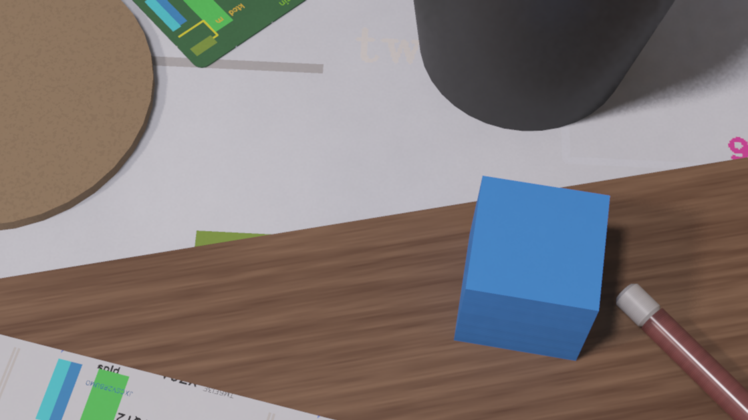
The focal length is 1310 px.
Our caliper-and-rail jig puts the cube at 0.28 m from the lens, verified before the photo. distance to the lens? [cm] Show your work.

Depth ≈ 28.0 cm (from the question)
No estimate is needed, so the answer is 28.0 cm.
